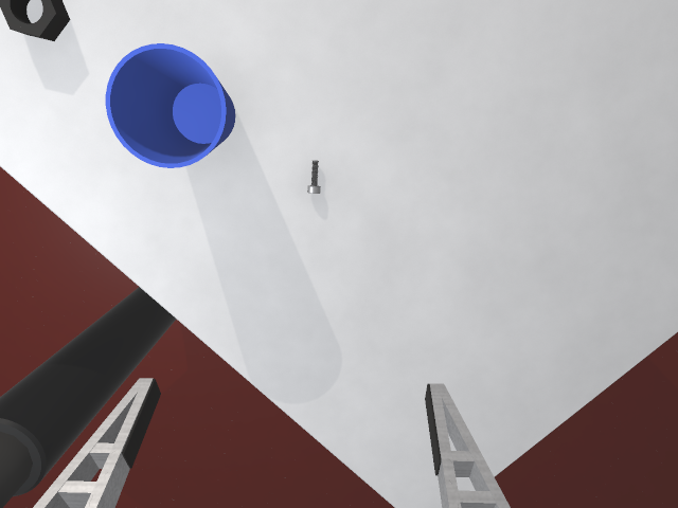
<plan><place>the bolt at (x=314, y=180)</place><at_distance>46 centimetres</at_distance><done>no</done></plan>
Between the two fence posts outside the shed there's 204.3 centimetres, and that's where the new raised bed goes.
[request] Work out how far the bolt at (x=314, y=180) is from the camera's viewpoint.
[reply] 40.4 centimetres
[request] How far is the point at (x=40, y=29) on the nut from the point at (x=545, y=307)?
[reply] 48.9 centimetres
